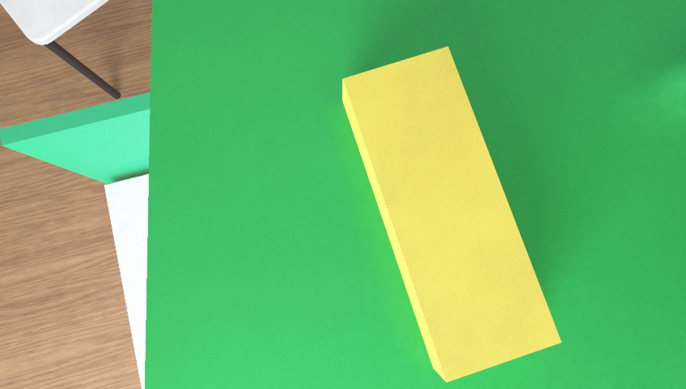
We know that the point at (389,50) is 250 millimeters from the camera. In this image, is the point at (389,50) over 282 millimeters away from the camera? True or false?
False.
